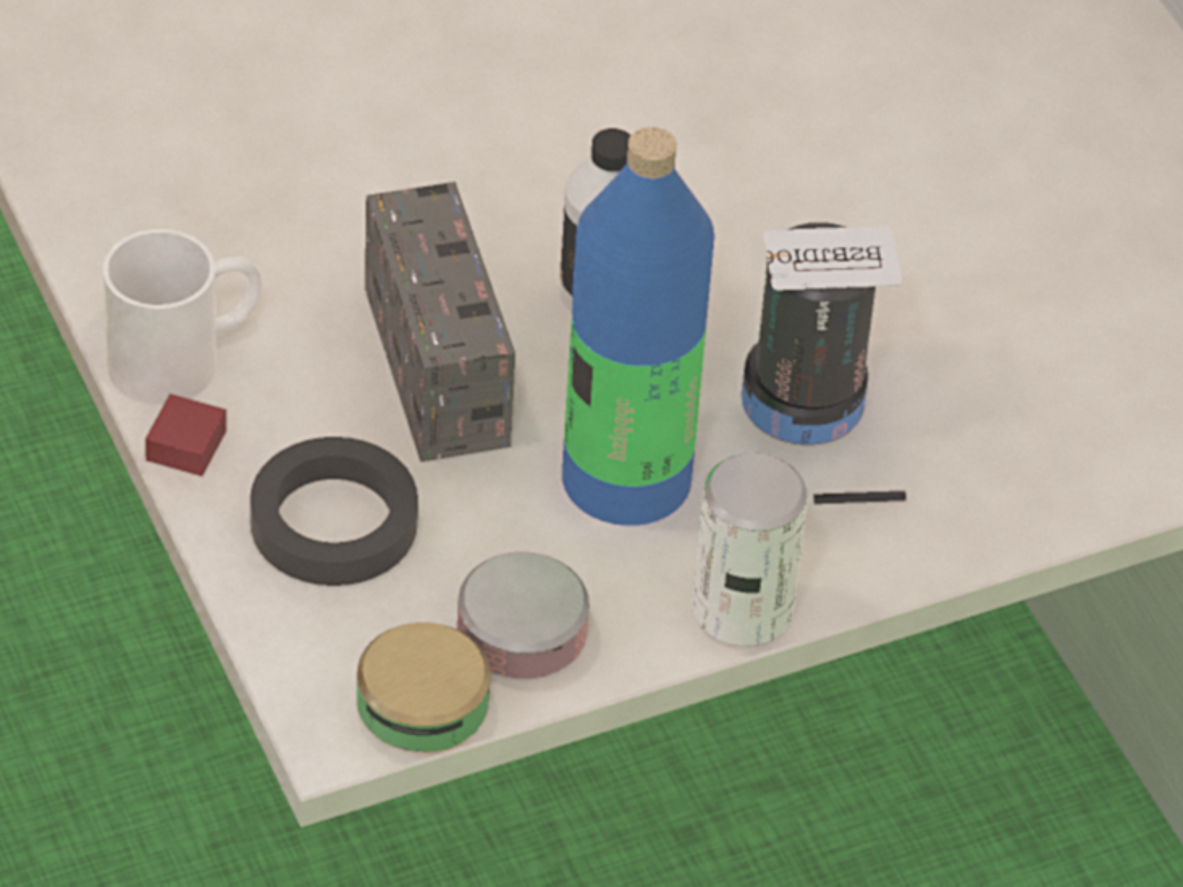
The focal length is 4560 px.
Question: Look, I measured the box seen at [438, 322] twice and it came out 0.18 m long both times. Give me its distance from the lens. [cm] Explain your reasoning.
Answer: True size = 18.0 cm (your figure)
Edge pixels: (398, 191), (481, 451)
Size in the image = √((481 − 398)² + (451 − 191)²) = 273 px
Distance from the camera = focal length × true size / size in the image = 4560 × 18.0 / 273 = 300.7 cm
